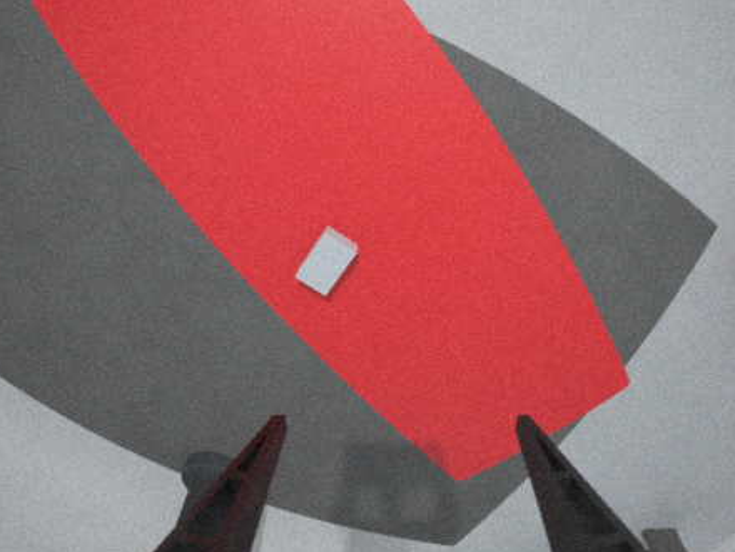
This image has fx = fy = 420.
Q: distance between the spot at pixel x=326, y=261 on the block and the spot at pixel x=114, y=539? Approx. 21.1 inches.
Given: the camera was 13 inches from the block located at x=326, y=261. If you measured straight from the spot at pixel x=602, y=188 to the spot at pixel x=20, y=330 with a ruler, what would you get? Approx. 25.6 inches.
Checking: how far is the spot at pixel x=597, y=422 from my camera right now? Approx. 66.9 inches.
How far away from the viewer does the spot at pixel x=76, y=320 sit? Approx. 15.3 inches.
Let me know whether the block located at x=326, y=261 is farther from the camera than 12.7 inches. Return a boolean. True
